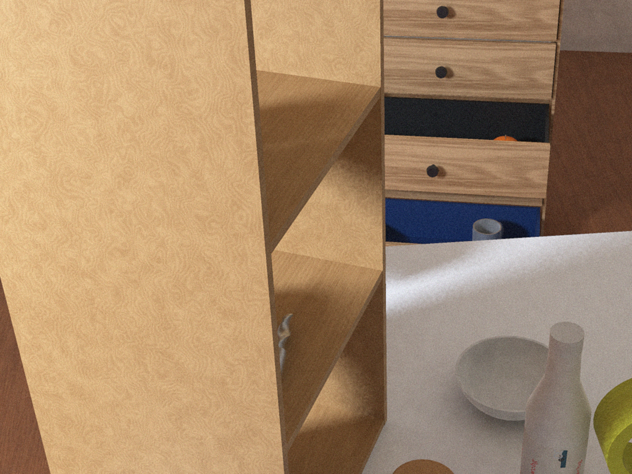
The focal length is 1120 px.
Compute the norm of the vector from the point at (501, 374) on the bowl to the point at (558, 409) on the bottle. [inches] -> 10.4 inches
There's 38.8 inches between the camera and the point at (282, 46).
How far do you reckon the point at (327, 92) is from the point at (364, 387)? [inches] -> 14.1 inches
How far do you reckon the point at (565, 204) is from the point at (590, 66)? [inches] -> 32.3 inches
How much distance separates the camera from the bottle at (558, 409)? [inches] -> 39.3 inches
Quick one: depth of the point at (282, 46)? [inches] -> 38.8 inches
